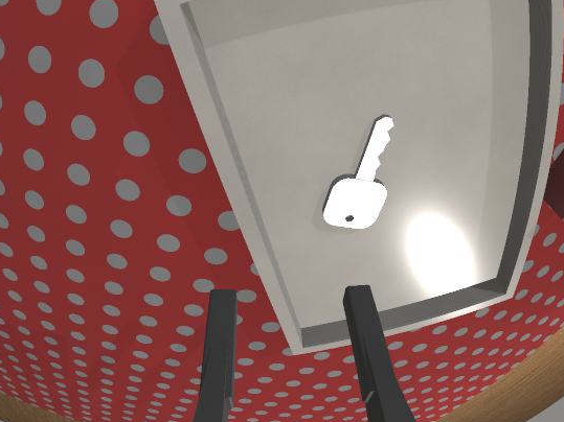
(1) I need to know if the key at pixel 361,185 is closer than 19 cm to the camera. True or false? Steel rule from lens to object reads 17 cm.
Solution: True
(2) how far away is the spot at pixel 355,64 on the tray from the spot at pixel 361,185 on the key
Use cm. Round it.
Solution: 6 cm
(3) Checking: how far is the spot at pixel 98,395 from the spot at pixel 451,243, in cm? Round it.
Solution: 39 cm
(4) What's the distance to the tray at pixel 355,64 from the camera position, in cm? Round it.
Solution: 14 cm
